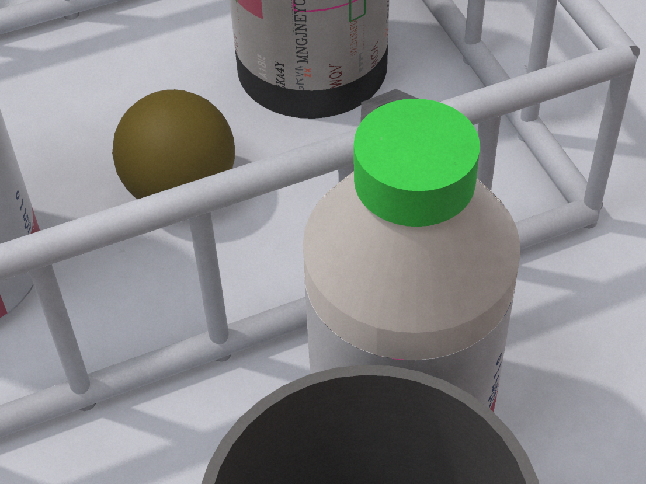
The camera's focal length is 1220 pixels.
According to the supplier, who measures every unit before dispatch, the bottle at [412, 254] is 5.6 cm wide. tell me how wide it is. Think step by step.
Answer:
Physical span = 5.6 cm (as stated)
So the width is 5.6 cm.
